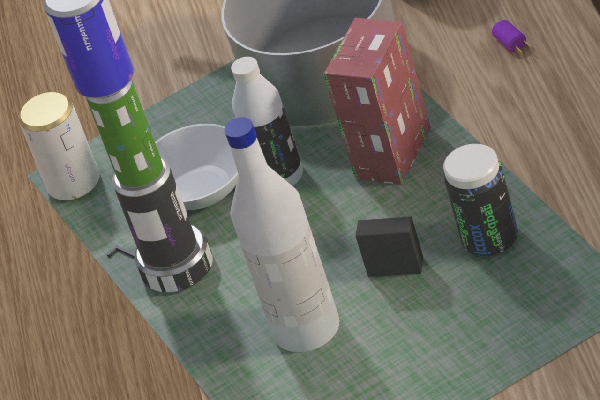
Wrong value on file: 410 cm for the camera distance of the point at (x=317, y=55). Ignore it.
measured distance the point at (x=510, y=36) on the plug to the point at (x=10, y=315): 129 cm
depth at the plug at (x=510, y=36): 319 cm
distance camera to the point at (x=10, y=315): 420 cm
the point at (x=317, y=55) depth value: 311 cm
